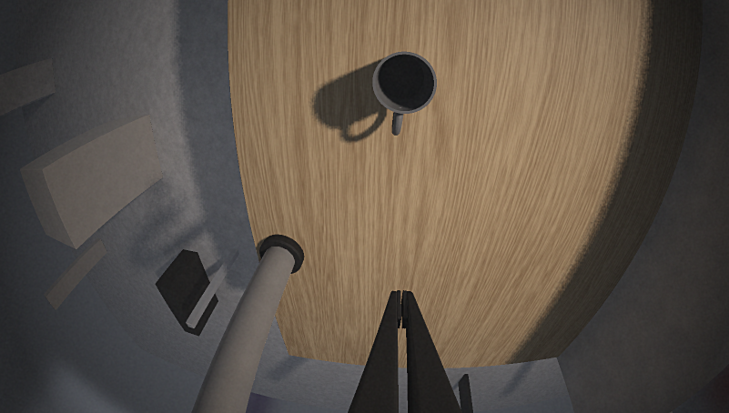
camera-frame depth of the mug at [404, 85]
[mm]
353 mm.
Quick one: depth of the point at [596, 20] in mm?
251 mm.
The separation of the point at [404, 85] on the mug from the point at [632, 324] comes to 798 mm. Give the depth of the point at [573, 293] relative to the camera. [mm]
541 mm.
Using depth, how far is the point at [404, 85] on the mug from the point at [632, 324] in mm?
798 mm.
